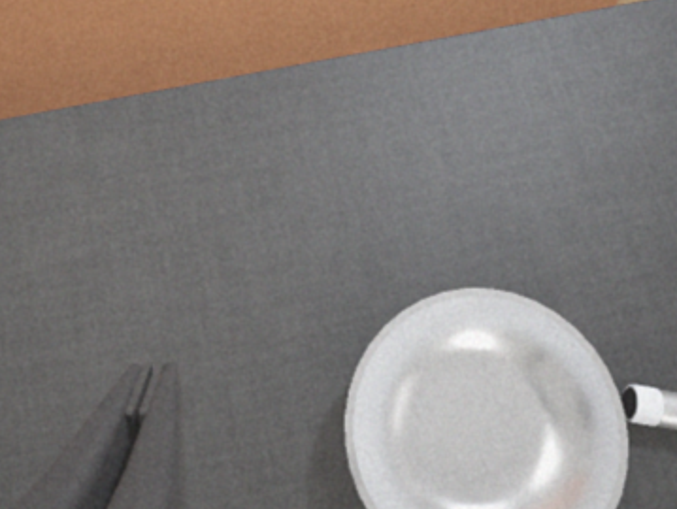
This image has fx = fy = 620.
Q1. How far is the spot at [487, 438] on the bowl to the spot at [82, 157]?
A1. 21 centimeters

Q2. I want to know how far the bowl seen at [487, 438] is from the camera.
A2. 25.2 centimeters

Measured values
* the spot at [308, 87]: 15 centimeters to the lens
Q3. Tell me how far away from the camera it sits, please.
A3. 15 centimeters

